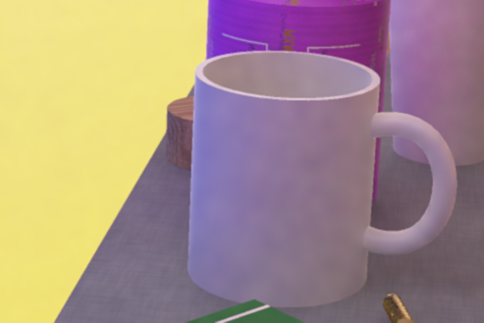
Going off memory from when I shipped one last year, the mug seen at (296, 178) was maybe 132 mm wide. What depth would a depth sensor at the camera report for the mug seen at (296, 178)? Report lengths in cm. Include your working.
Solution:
True size ≈ 11.0 cm
Endpoints: (192, 175), (456, 185)
Size in pixels = √((456 - 192)² + (185 - 175)²) = 264 px
Focal length ≈ 1610 px
Distance from the camera = focal length × true size / size in pixels = 1610 × 11.0 / 264 = 67.1 cm
